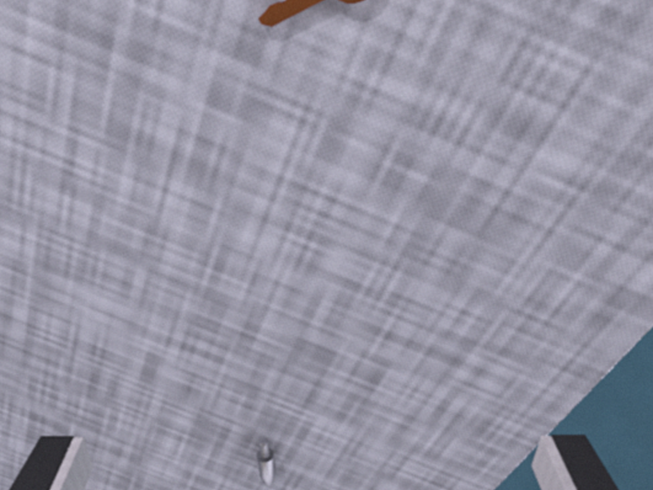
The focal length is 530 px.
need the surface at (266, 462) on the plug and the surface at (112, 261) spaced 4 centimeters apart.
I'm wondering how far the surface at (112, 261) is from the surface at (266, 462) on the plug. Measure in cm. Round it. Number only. 13
